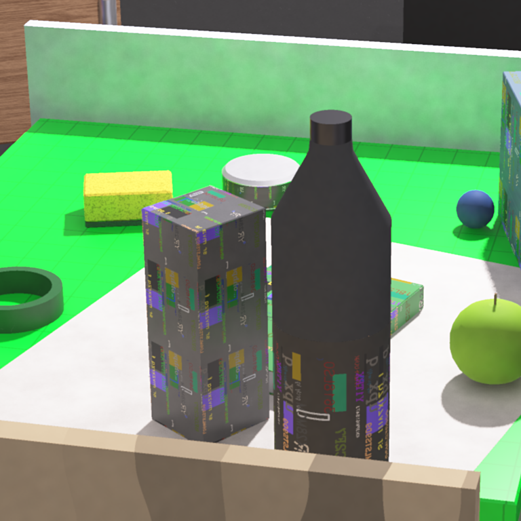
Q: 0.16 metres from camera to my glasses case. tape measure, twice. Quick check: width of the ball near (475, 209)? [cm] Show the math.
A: Depth: about 191.9 cm
Endpoints: (456, 209), (494, 209)
Apparent size = 494 - 456 = 38 px
Focal length: about 1890 px
Real size = depth * apparent size / focal length = 191.9 * 38 / 1890 = 3.9 cm
